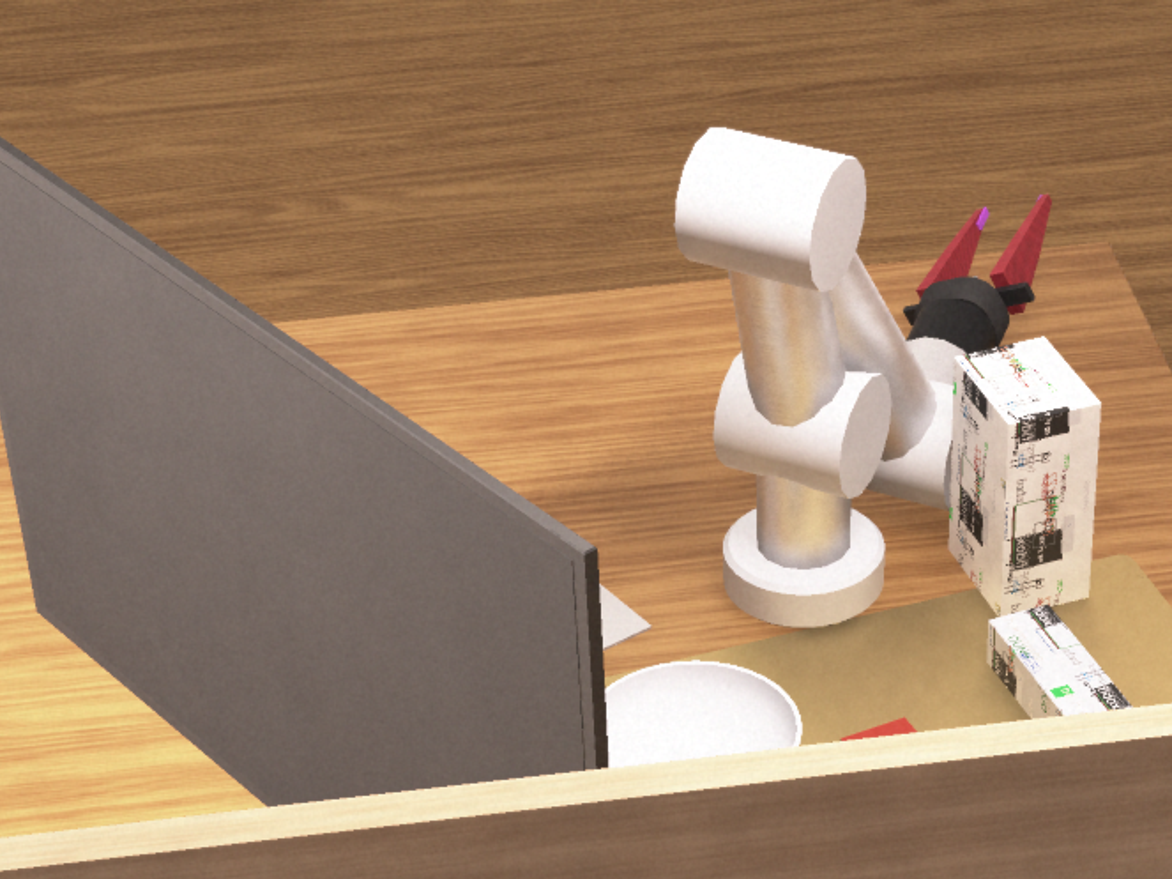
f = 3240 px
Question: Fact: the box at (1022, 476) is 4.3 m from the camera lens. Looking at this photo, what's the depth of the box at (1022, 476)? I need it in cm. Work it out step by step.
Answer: Depth ≈ 430.0 cm (given)
Answer: 430.0 cm
